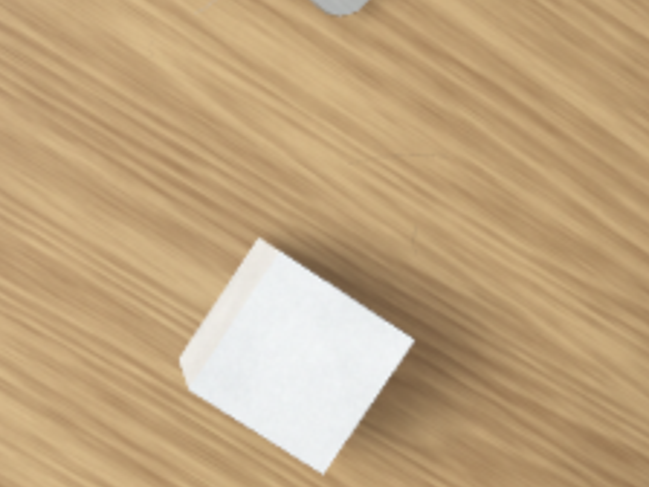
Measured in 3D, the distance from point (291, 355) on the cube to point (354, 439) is 2.2 in.
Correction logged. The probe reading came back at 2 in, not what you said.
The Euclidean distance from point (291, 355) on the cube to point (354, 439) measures 2 in.
